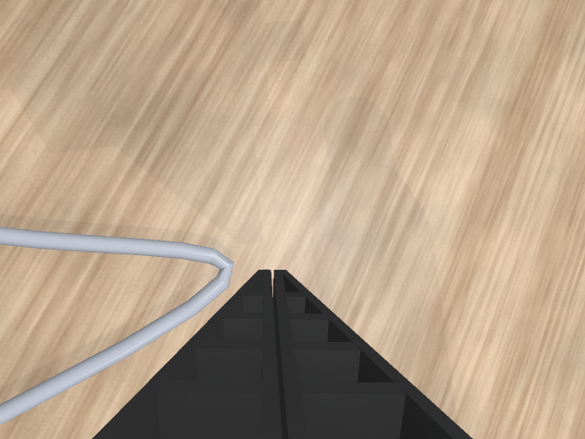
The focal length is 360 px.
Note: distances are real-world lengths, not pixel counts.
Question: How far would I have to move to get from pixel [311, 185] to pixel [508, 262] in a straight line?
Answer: About 0.111 meters

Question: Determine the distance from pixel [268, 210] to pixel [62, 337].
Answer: About 0.098 meters

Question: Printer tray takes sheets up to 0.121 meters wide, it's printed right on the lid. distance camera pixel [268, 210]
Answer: About 0.163 meters

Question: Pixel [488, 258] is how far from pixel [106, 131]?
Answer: About 0.191 meters

